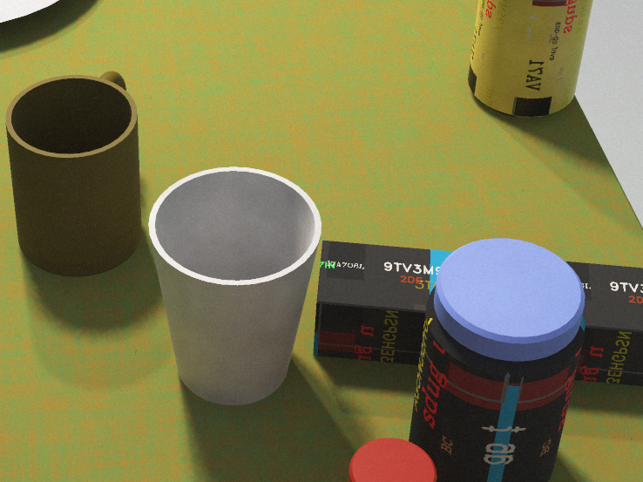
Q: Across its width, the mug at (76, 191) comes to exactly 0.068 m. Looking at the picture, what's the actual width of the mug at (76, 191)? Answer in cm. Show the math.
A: True size = 6.8 cm (as stated)
Answer: 6.8 cm
